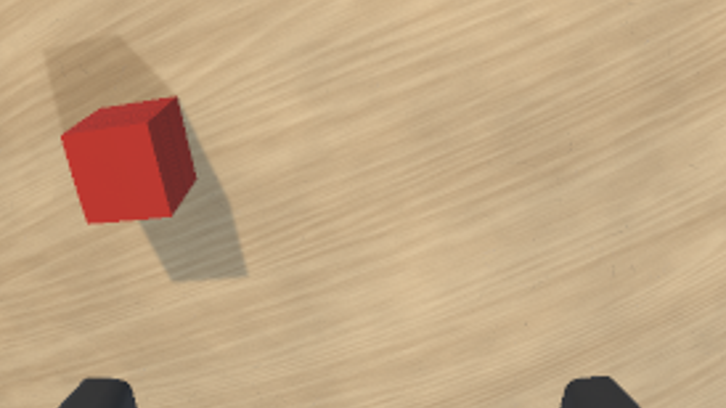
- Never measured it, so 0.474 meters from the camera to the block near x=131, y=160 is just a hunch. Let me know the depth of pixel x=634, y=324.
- 0.247 meters
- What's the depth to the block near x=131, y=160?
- 0.179 meters
